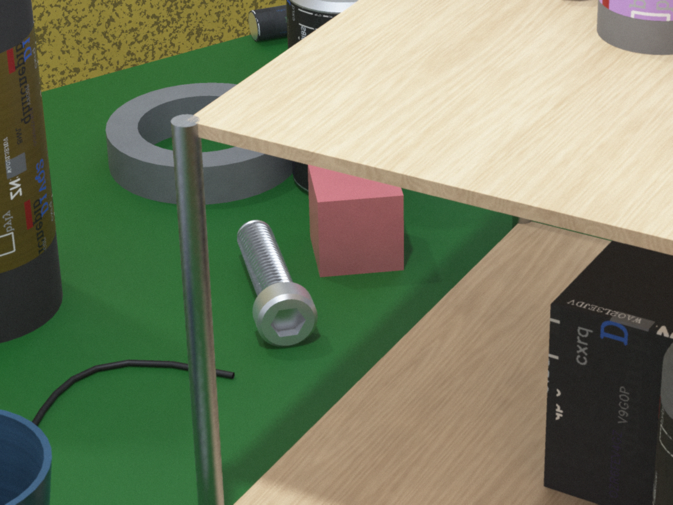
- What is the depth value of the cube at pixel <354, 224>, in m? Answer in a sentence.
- The range from the camera to the cube at pixel <354, 224> is 1.027m.
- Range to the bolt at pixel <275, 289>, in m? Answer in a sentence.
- In camera coordinates, the bolt at pixel <275, 289> has a depth of 0.971m.
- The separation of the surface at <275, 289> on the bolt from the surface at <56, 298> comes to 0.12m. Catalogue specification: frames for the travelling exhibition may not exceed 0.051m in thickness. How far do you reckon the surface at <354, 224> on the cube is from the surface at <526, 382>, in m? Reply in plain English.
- Straight-line distance, the surface at <354, 224> on the cube to the surface at <526, 382>: 0.141m.
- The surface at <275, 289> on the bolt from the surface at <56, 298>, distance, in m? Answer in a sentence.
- The segment joining the surface at <275, 289> on the bolt and the surface at <56, 298> has a length of 0.12m.
